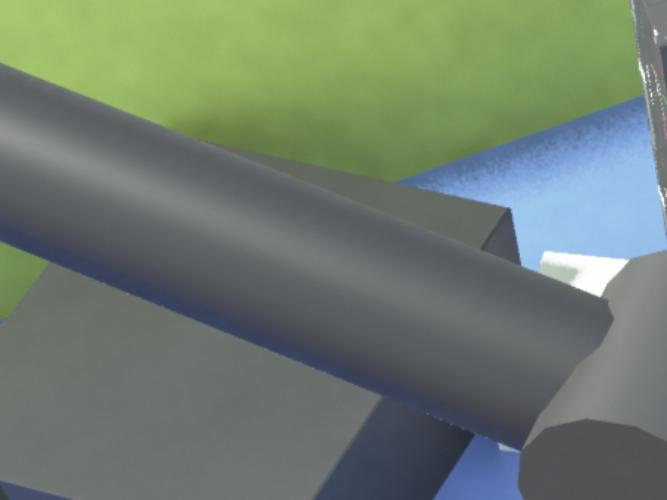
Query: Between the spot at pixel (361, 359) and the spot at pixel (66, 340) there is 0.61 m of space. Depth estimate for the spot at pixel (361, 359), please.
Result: 1.74 m from the camera.
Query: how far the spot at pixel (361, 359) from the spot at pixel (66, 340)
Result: 0.61 m
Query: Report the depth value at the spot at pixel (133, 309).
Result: 2.34 m.
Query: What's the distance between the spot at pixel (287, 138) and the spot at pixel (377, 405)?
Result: Straight line: 0.26 m.
